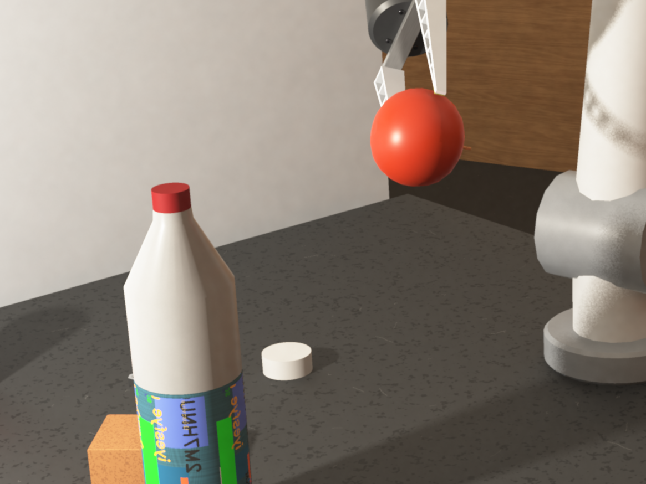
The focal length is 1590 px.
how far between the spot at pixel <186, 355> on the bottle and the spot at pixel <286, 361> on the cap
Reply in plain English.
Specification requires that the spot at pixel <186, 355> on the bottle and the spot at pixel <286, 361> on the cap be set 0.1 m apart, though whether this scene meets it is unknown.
It's about 0.41 m.
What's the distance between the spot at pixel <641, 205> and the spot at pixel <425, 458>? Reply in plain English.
~0.33 m
